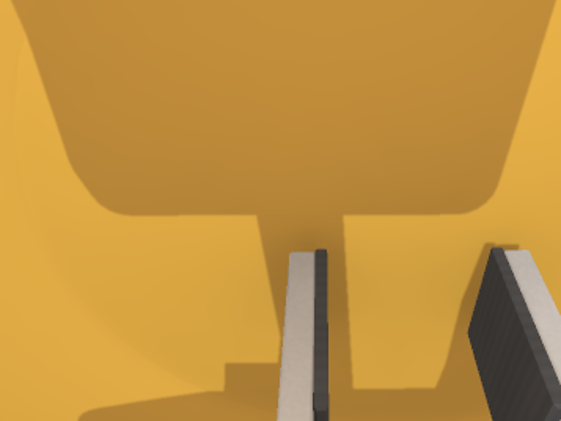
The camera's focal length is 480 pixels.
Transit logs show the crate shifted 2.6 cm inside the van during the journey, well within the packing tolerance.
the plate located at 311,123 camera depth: 7 cm
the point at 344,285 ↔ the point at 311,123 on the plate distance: 3.5 cm
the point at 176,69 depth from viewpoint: 6.6 cm
